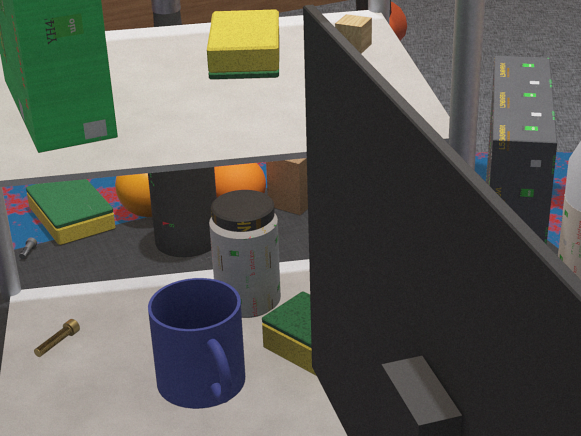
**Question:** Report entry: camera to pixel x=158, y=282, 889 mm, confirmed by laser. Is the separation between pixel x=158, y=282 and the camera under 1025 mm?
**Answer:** Yes

